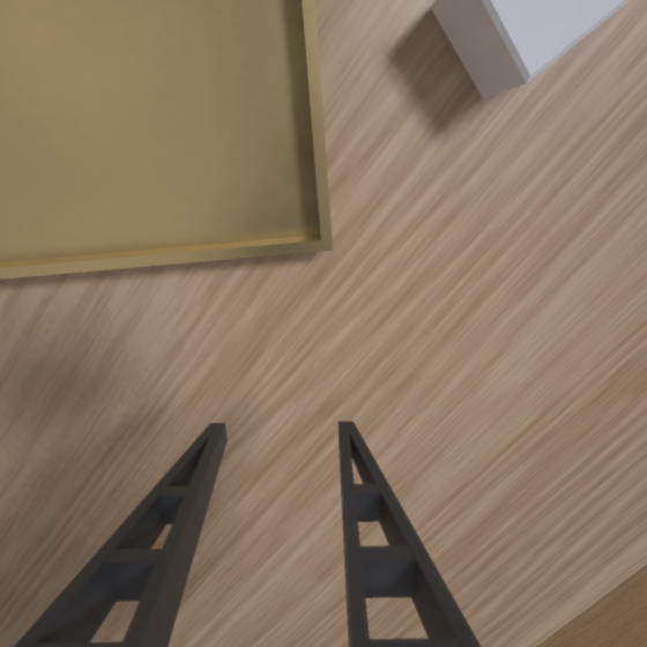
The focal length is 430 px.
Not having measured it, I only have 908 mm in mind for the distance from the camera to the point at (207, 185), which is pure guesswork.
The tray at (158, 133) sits 127 mm from the camera.
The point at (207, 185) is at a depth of 132 mm.
